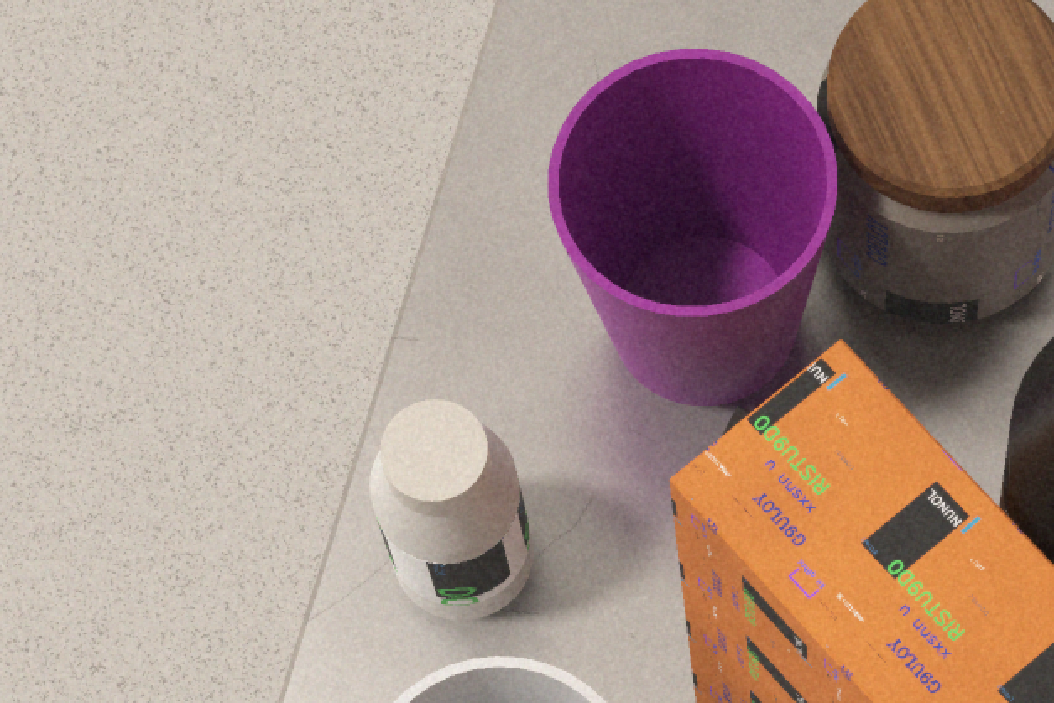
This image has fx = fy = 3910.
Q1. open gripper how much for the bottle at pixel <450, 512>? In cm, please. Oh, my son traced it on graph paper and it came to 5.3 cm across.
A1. 5.3 cm

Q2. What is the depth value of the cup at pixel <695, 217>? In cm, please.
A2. 152.3 cm

